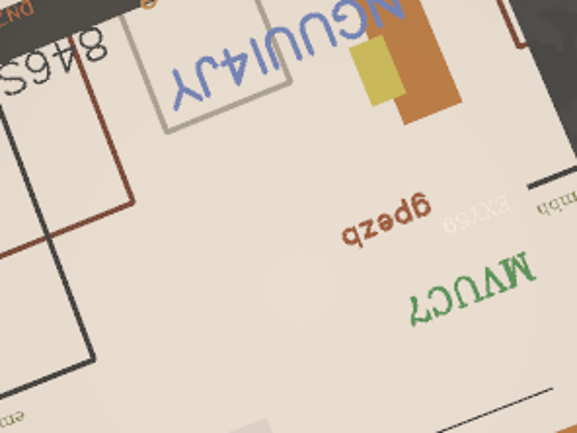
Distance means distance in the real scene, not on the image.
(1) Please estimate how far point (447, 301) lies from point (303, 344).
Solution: 1.2 inches
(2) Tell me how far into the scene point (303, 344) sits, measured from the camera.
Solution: 6.9 inches
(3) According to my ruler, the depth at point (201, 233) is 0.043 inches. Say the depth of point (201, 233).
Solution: About 7 inches, going by the photo. Is 0.043 inches a typo?
